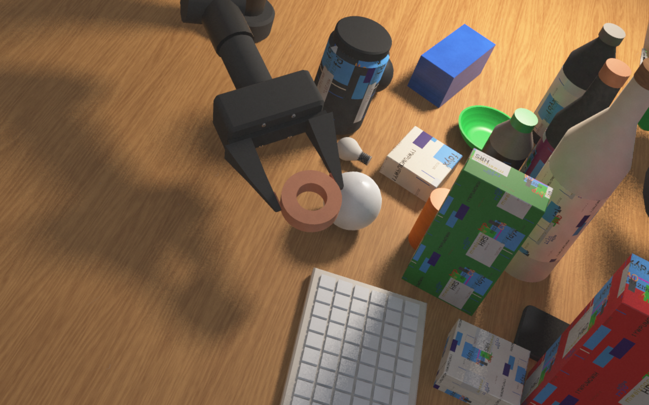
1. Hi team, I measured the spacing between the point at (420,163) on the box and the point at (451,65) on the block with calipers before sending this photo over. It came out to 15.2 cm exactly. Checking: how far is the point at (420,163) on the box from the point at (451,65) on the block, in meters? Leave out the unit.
0.152
